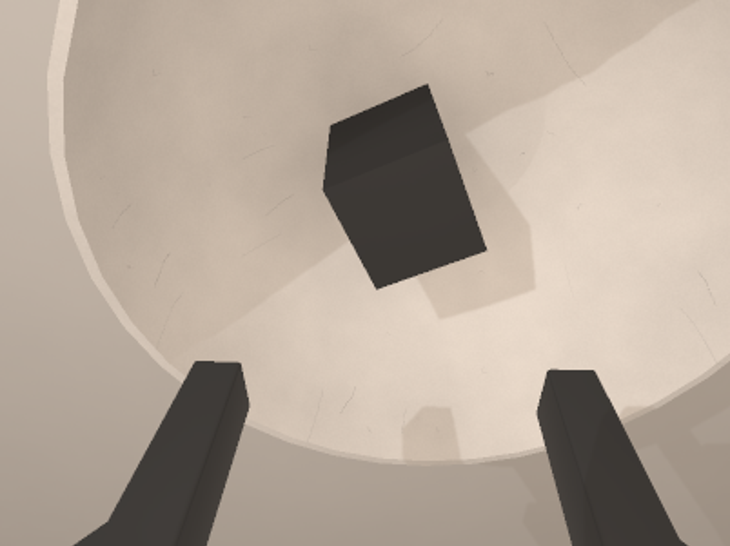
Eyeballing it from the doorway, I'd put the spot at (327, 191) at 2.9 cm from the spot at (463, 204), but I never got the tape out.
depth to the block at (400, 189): 14.9 cm.
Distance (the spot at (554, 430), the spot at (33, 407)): 29.1 cm.
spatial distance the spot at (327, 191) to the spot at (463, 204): 4 cm.
